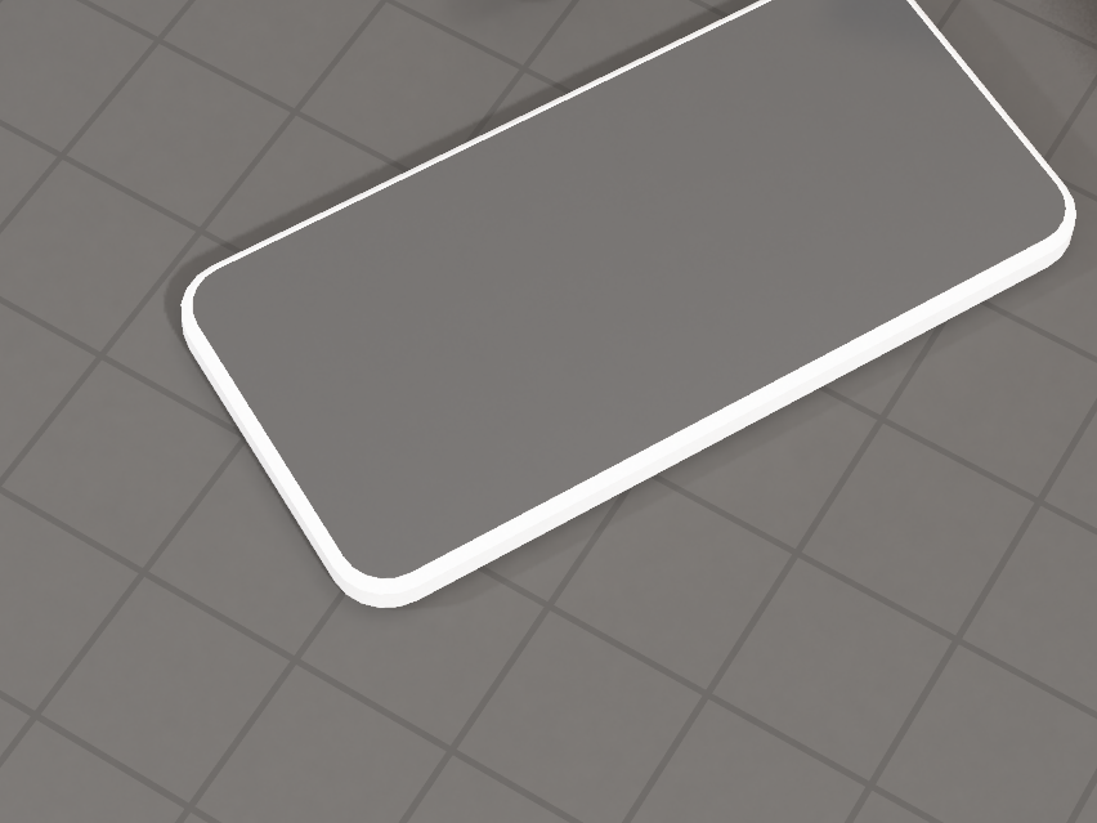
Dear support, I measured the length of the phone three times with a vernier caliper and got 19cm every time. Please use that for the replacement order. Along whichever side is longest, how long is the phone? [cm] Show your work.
Physical size ≈ 19.0 cm, as given
There's nothing to calculate: the length is 19.0 cm.
